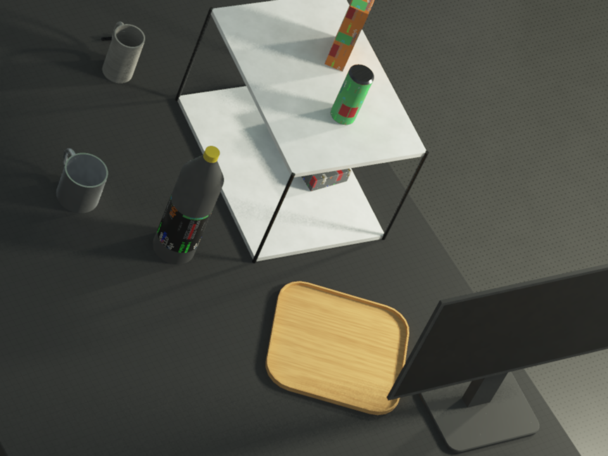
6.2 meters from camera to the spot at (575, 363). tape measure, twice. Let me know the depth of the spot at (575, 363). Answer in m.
6.2
